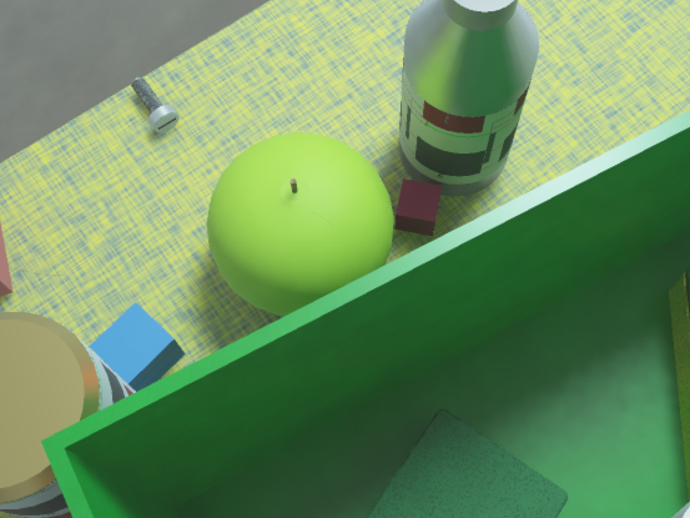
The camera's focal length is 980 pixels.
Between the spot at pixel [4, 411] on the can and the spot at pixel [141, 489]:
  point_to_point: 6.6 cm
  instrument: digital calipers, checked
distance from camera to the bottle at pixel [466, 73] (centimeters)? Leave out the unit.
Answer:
38.7
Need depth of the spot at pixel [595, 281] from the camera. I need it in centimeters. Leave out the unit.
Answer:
46.8
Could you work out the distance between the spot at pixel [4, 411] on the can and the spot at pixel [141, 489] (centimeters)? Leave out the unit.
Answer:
6.6
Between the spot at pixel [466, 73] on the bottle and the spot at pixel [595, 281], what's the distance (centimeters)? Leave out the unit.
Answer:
13.8
